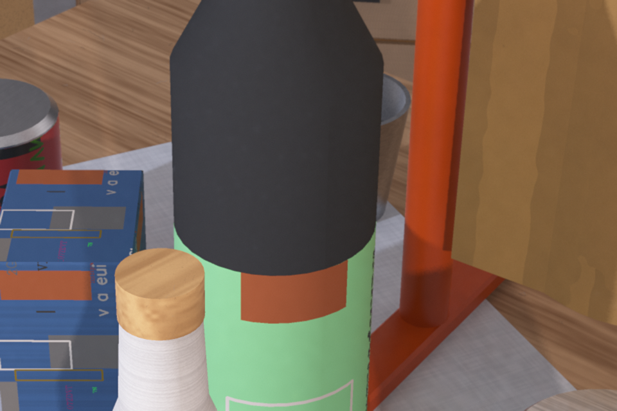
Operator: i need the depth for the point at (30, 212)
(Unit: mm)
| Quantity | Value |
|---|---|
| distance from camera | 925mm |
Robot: In camera coordinates, the point at (30, 212) has a depth of 925mm.
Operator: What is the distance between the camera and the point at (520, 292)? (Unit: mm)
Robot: The camera sees the point at (520, 292) at a depth of 1160mm.
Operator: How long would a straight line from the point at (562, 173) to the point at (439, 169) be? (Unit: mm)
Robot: A straight line from the point at (562, 173) to the point at (439, 169) would be 91mm long.
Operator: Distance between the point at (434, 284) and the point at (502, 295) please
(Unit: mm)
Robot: A straight line from the point at (434, 284) to the point at (502, 295) would be 96mm long.
